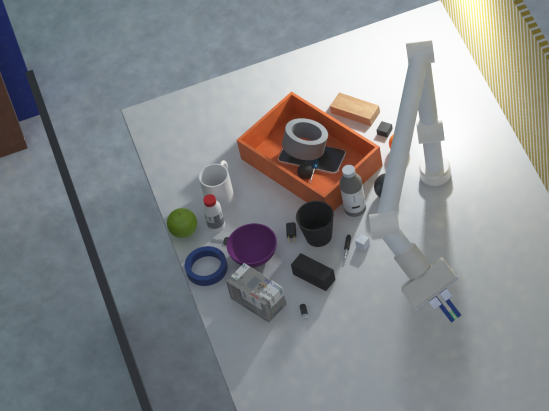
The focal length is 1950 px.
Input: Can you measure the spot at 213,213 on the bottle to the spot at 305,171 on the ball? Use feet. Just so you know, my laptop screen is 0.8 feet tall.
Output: 0.8
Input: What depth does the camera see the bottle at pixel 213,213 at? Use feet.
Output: 15.4
